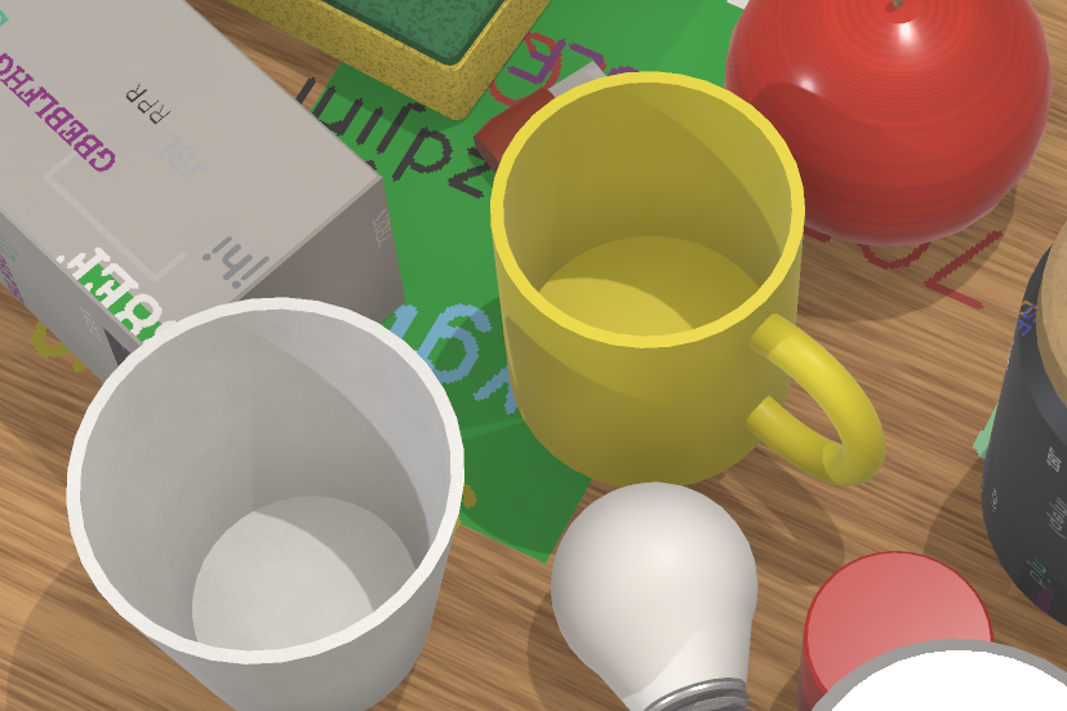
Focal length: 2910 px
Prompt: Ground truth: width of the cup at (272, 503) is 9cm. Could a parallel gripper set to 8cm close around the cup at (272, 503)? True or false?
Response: False

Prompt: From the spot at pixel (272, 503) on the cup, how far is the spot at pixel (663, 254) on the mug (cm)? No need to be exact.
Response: 12cm

